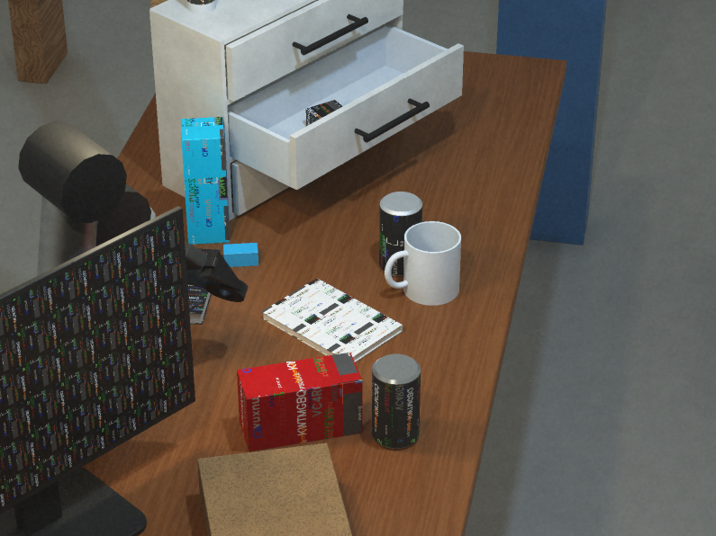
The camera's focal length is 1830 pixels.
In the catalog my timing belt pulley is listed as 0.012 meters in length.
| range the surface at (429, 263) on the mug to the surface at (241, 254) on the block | 0.31 meters |
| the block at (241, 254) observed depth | 2.88 meters |
